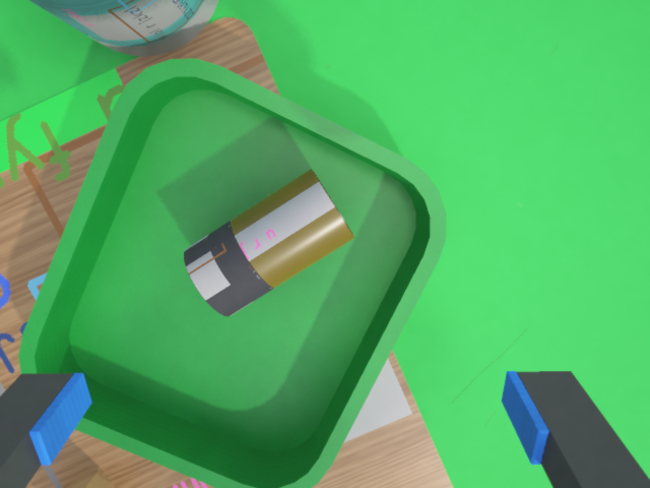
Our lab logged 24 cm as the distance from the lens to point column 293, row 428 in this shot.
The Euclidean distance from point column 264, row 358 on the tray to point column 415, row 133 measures 13.7 cm.
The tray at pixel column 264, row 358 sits 23.4 cm from the camera.
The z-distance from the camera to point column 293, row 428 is 24 cm.
